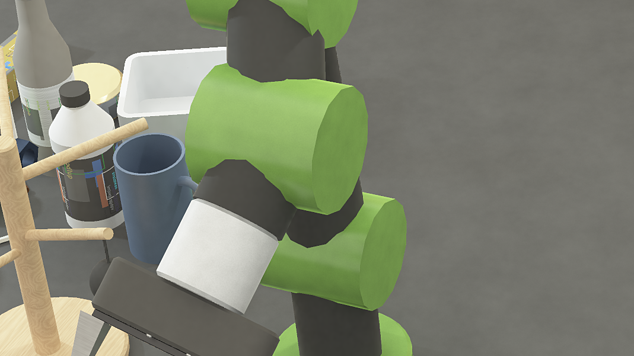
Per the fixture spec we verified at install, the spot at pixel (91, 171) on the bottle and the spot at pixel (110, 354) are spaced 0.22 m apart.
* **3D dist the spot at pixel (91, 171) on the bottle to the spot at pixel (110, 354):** 0.22 m
